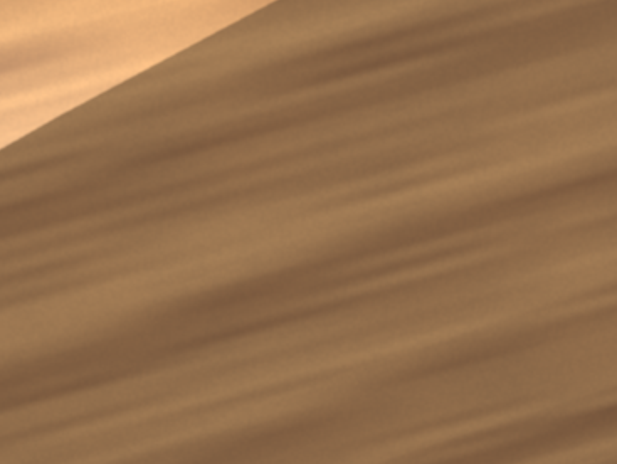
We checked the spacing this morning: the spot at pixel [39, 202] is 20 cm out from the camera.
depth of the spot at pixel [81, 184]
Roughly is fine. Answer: 20 cm
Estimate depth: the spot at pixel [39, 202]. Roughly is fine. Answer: 20 cm
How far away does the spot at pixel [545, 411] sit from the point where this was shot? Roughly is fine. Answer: 20 cm
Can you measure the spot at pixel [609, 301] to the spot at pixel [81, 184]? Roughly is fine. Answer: 9 cm
